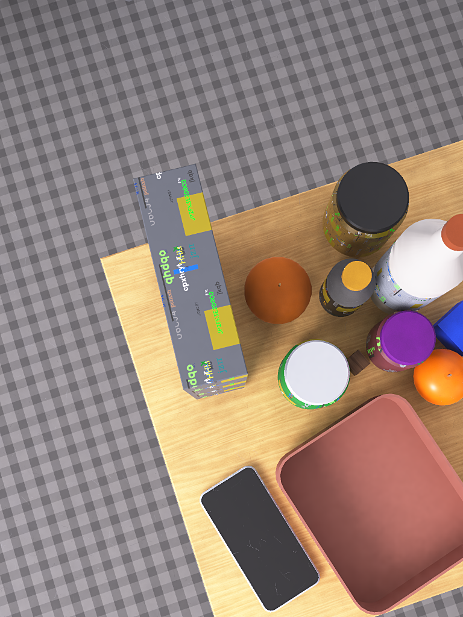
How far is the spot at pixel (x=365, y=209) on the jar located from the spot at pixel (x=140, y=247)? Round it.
Roughly 11 inches in a straight line.
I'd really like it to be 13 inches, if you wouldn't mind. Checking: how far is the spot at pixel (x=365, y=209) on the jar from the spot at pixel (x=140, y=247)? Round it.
Just about 11 inches.
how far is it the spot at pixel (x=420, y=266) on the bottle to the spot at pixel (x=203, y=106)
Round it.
Roughly 50 inches.
